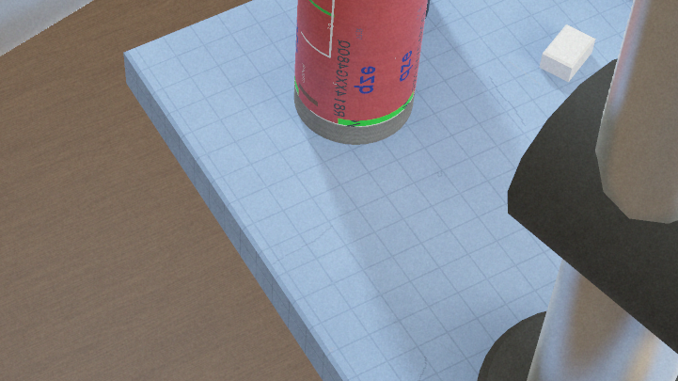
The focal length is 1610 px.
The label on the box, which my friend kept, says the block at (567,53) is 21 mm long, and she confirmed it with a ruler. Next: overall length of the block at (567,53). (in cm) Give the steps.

Physical size = 2.1 cm (given)
There's nothing to calculate: the length is 2.1 cm.
